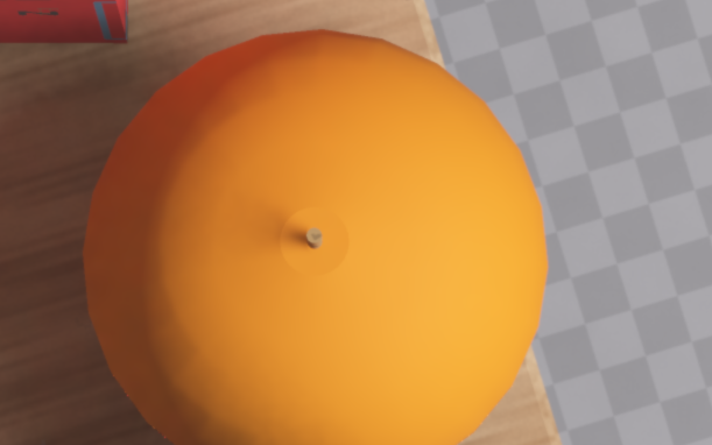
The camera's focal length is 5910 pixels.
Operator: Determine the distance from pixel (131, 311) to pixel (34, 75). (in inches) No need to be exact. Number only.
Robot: 3
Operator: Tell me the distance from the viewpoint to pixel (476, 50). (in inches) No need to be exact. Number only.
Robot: 73
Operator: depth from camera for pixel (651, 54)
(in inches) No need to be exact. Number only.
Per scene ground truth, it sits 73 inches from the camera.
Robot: 73
